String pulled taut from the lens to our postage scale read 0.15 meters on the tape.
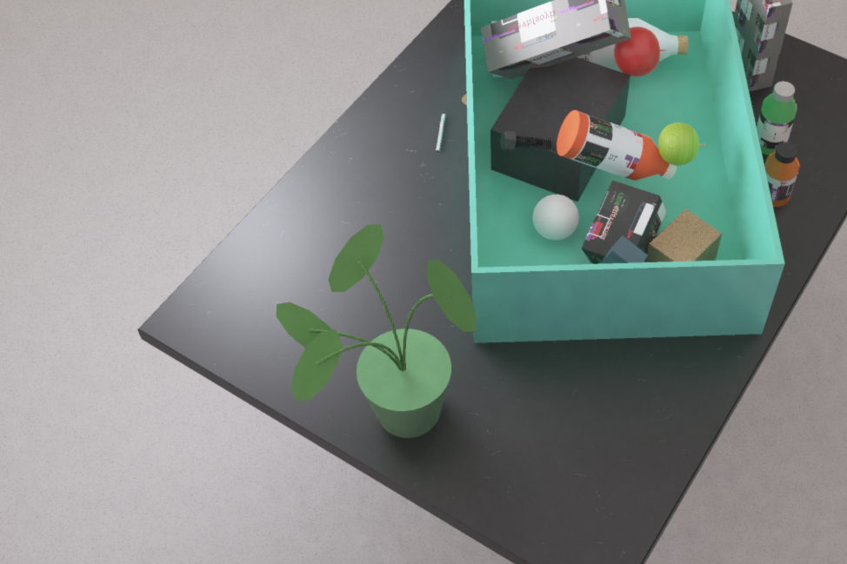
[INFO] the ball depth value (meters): 1.74
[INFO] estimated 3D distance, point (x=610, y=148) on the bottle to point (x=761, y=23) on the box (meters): 0.34
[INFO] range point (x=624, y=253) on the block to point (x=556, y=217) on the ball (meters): 0.14
